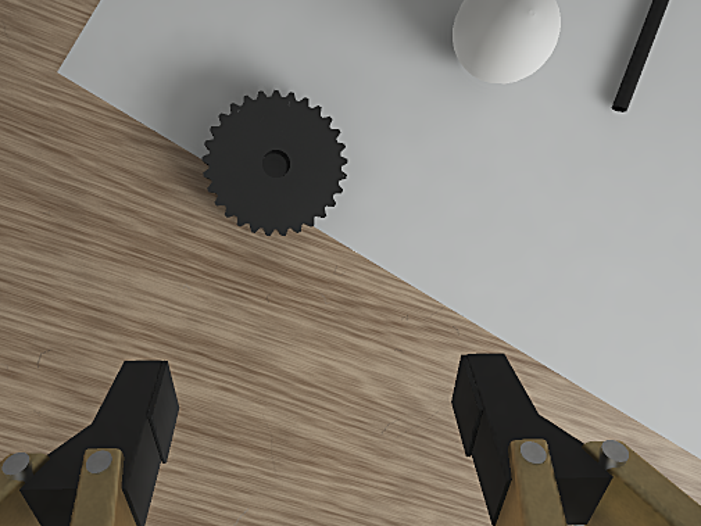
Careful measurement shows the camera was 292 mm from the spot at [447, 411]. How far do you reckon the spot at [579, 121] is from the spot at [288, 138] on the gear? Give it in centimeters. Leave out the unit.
15.9
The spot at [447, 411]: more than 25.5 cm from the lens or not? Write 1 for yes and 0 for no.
1
